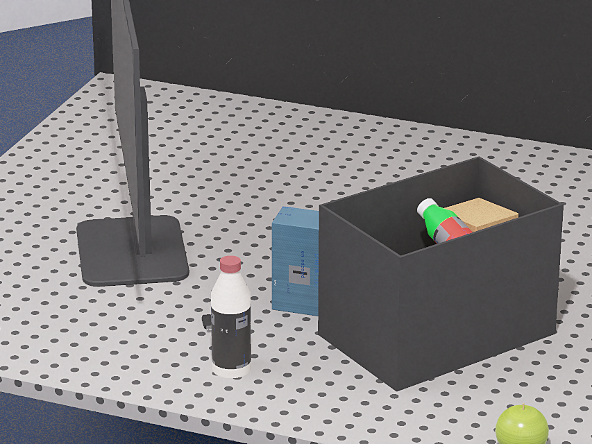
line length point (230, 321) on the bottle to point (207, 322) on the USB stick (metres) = 0.18
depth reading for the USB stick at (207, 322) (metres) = 3.38
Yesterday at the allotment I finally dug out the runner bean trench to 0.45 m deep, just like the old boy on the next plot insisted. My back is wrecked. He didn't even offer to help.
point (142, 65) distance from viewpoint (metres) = 4.21
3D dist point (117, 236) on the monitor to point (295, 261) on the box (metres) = 0.38
